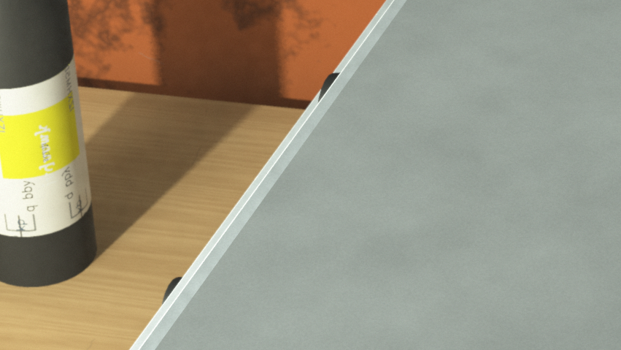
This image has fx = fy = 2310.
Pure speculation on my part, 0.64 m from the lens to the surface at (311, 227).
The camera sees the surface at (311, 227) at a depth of 0.71 m.
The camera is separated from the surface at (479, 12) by 0.82 m.
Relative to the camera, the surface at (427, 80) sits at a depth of 0.78 m.
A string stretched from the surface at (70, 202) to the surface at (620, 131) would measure 0.76 m.
